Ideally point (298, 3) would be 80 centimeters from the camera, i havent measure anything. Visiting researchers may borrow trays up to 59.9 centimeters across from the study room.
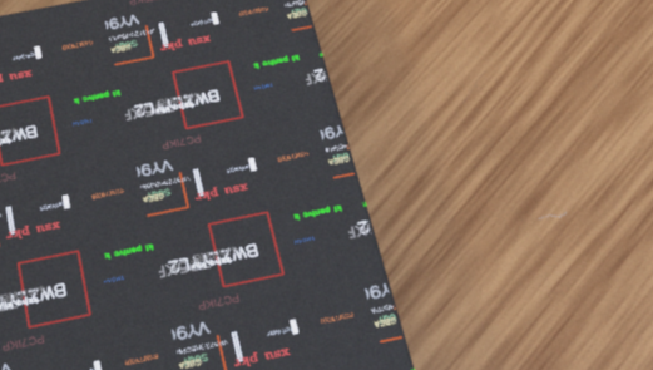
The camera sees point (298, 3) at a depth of 56 centimeters.
